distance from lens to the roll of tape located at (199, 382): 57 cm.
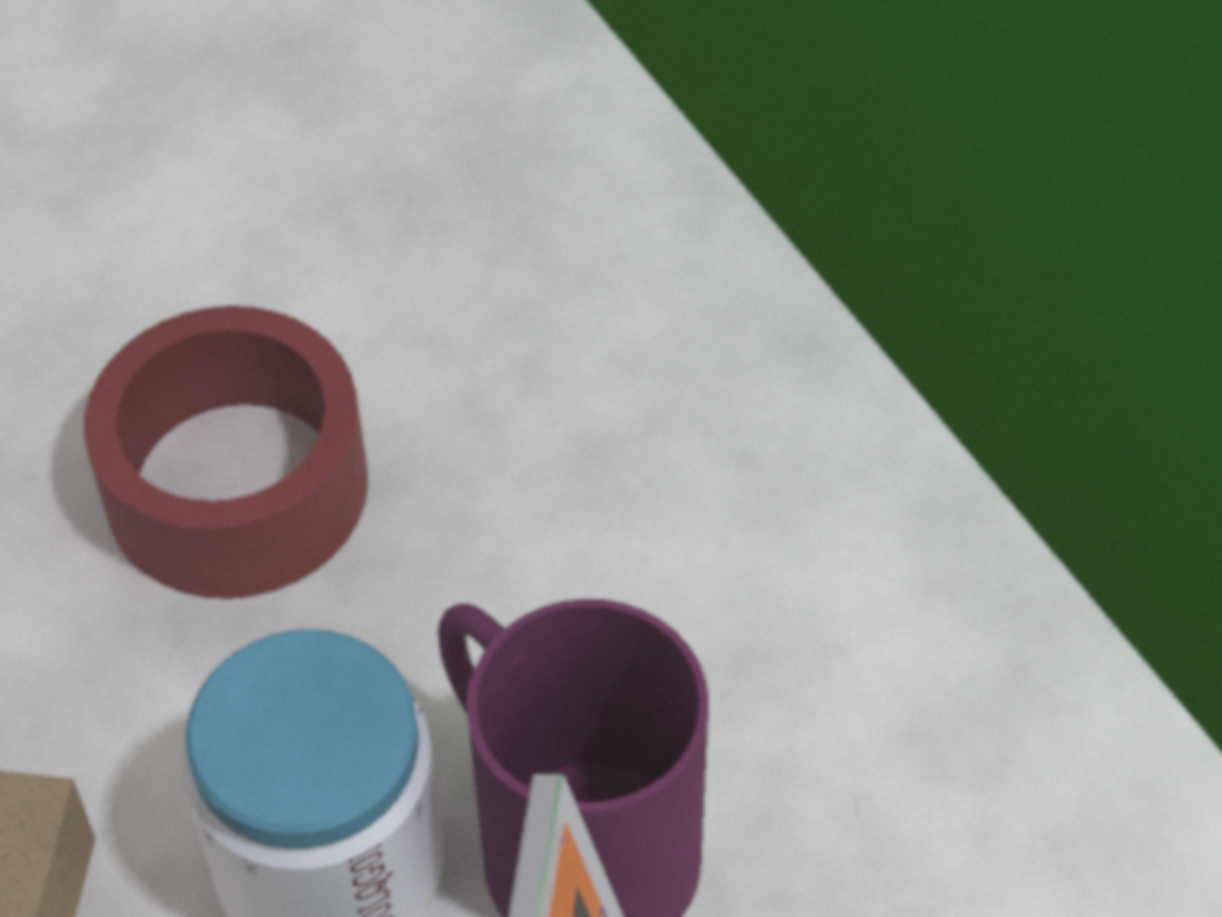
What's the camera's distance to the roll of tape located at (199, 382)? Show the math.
Distance ~ 57.0 cm, as given
There's nothing to calculate: the depth is 57.0 cm.
